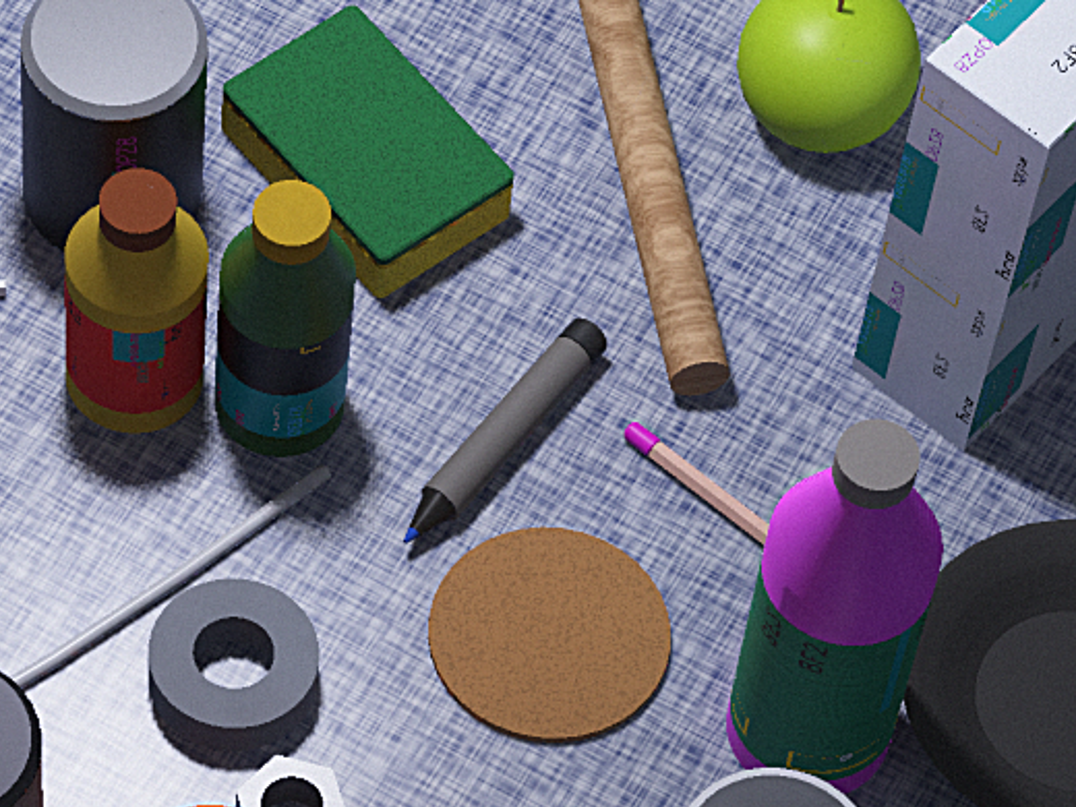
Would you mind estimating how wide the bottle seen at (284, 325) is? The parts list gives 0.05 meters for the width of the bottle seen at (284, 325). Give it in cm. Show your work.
True size = 5.0 cm (from the question)
Answer: 5.0 cm
